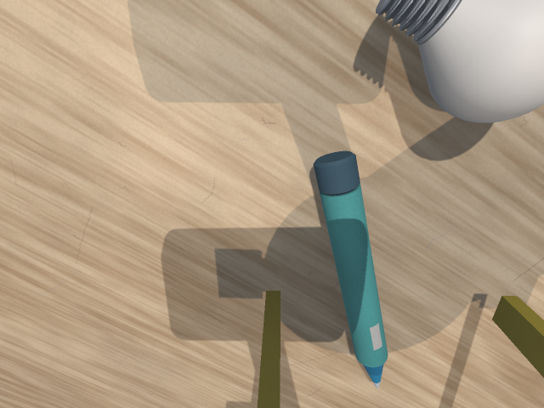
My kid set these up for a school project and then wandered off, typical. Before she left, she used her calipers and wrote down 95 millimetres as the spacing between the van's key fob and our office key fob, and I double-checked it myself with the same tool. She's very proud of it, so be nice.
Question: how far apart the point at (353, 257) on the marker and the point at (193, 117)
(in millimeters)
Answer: Just about 73 millimetres.

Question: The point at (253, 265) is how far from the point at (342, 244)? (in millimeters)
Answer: About 40 millimetres, straight-line.

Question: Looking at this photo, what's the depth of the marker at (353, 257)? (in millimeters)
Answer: That's 96 millimetres.

